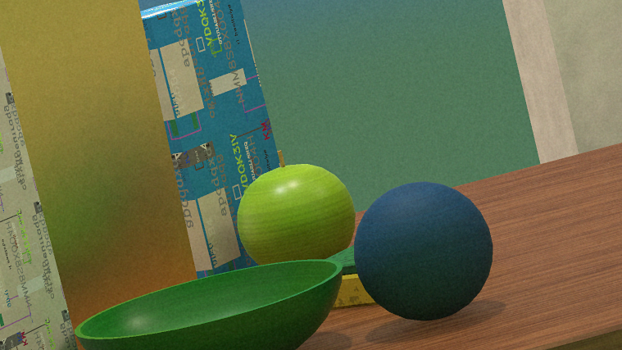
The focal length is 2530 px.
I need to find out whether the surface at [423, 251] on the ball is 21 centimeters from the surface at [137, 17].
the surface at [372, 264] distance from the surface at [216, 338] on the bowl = 9 centimeters
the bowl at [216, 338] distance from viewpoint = 123 centimeters
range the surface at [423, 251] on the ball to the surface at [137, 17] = 26 centimeters
